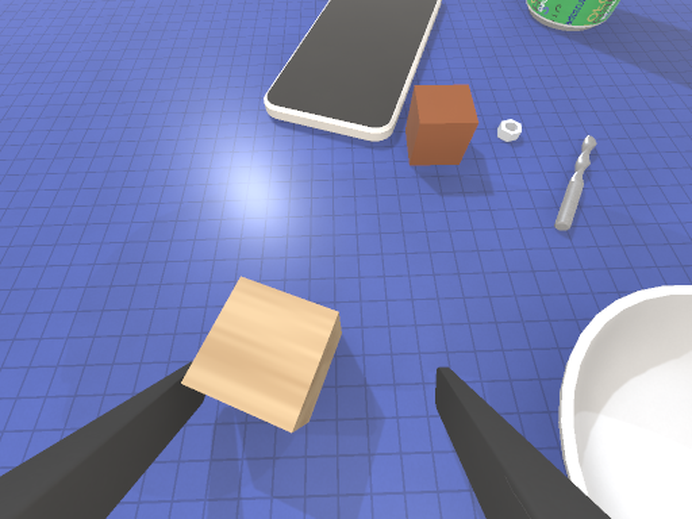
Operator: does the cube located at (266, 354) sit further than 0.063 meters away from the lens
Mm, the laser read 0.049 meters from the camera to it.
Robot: no
